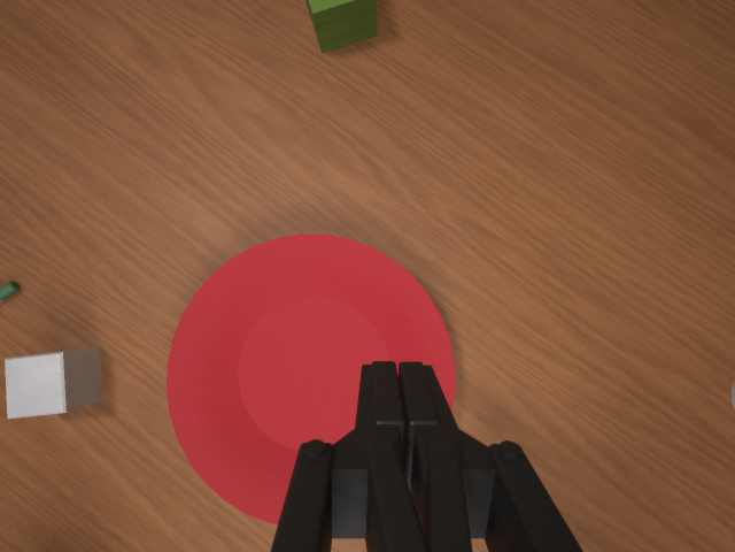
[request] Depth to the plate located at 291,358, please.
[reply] approximately 27.4cm
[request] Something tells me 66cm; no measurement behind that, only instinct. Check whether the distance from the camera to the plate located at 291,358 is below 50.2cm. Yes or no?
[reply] yes
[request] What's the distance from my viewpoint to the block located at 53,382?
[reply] approximately 24.7cm
